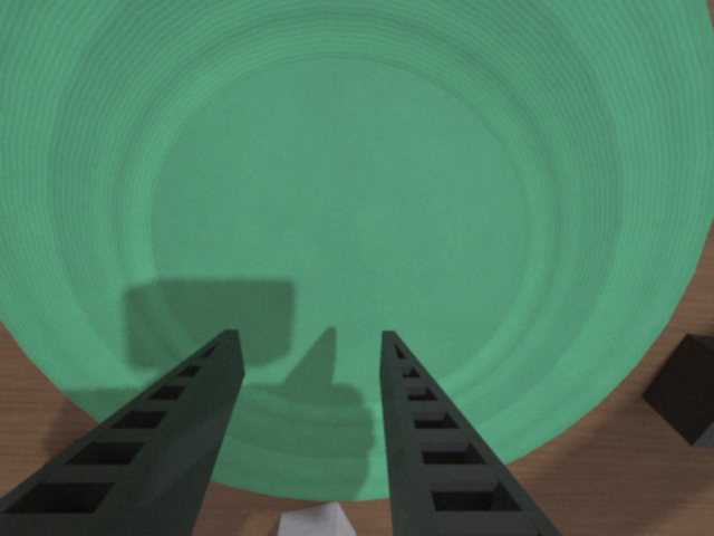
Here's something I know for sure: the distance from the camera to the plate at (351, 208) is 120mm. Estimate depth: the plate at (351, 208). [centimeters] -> That's 12 cm.
